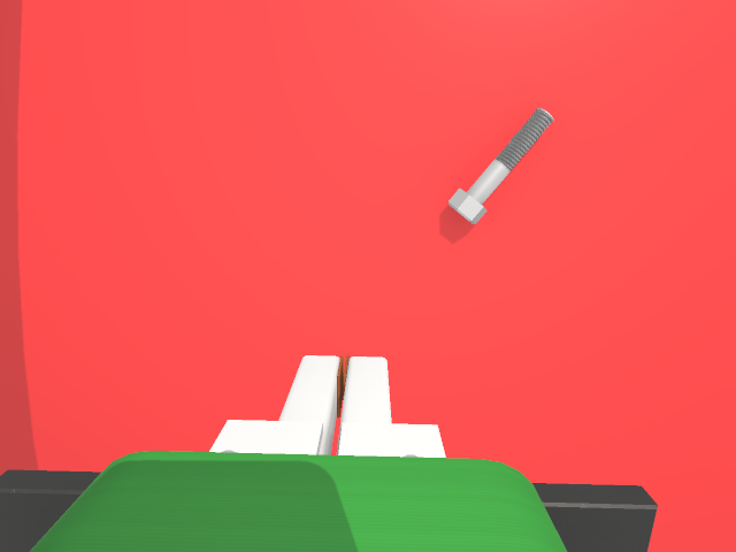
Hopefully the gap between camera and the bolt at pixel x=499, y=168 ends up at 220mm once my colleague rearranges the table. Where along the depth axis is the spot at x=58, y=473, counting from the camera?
About 83mm from the camera.

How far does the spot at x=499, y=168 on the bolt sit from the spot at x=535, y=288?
It's about 69mm.

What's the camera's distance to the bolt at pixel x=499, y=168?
The depth is 194mm.

